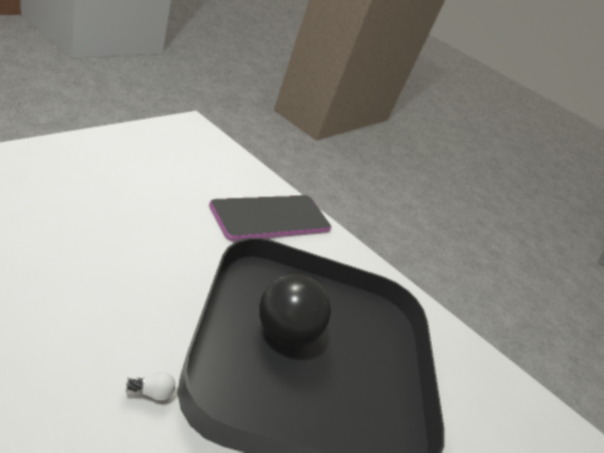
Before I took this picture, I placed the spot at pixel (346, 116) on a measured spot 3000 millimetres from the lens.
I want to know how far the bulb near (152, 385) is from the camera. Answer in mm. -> It's 468mm away.
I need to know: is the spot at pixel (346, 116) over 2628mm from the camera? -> Yes.
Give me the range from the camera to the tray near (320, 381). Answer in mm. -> The camera is 558mm from the tray near (320, 381).
